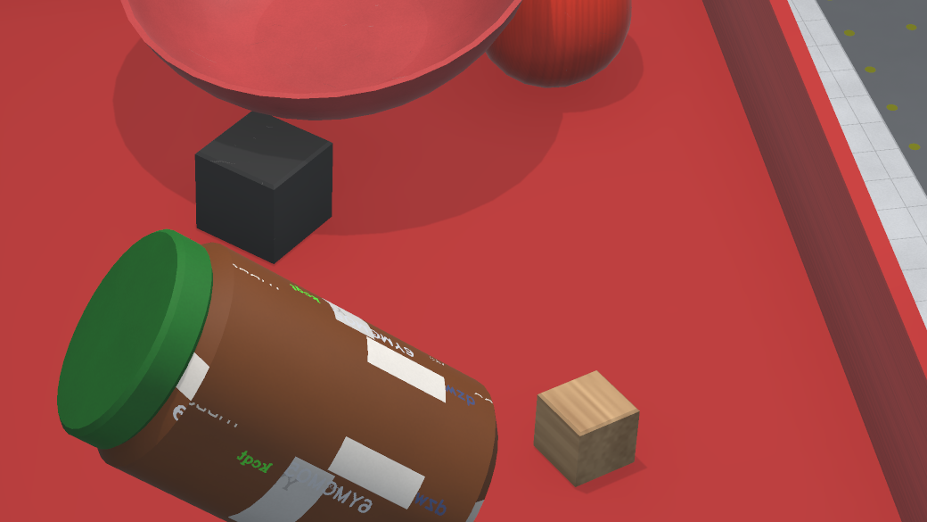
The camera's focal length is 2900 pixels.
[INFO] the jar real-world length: 16 cm
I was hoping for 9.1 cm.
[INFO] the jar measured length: 16 cm
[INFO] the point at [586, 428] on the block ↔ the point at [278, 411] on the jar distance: 18.1 cm
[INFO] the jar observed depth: 100.5 cm
